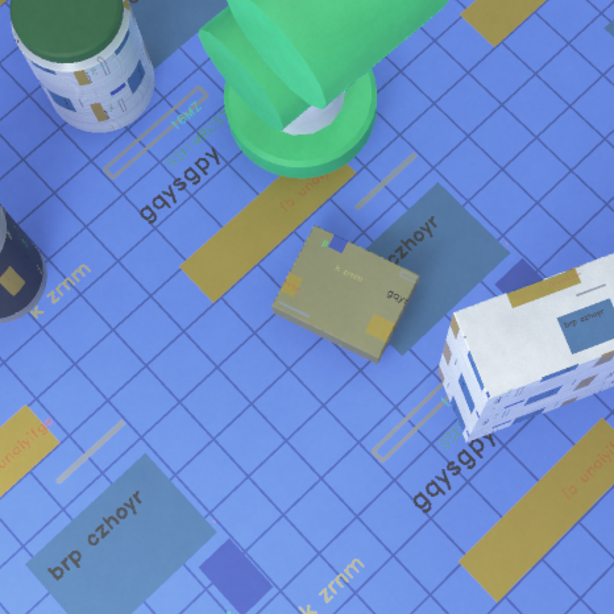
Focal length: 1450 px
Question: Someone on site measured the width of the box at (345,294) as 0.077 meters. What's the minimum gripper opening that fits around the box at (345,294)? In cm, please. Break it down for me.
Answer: True span = 7.7 cm (from the question)
There's nothing to calculate: the width is 7.7 cm.
